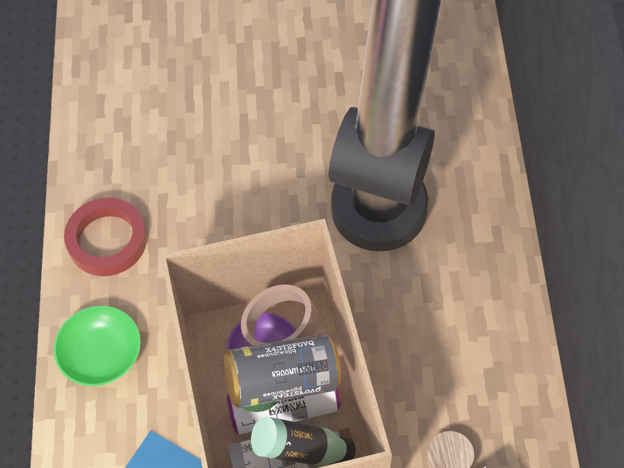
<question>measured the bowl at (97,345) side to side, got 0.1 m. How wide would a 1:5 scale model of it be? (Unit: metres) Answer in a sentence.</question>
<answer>That would be 0.02 m.</answer>
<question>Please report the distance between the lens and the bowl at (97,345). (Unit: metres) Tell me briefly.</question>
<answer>Depth: 1.34 m.</answer>
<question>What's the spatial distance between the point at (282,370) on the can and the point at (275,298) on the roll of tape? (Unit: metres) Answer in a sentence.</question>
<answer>I get 0.14 m.</answer>
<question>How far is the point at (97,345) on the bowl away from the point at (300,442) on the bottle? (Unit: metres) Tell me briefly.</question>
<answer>0.31 m</answer>
